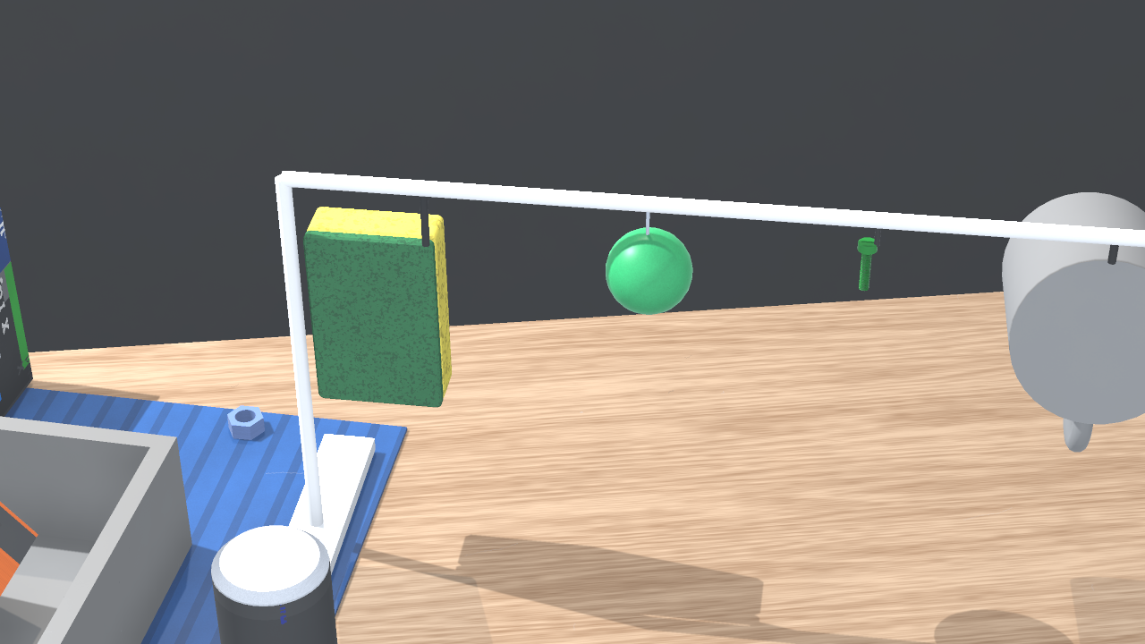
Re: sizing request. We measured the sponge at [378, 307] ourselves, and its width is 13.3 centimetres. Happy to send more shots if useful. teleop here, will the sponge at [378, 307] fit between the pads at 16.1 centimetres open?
Yes
